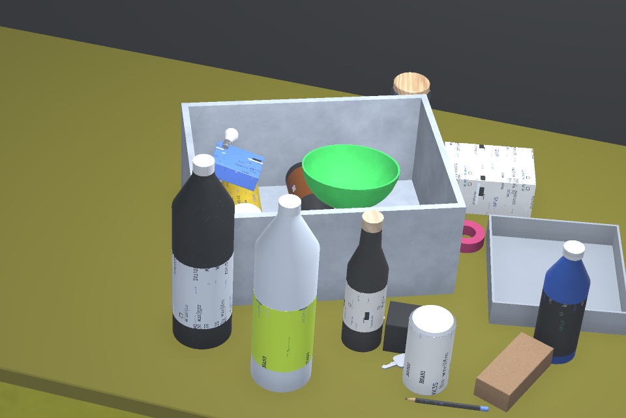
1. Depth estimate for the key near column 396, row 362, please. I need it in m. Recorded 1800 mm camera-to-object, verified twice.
1.8 m.
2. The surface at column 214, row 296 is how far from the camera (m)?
1.76 m.
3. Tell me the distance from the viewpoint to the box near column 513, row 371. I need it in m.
1.76 m.
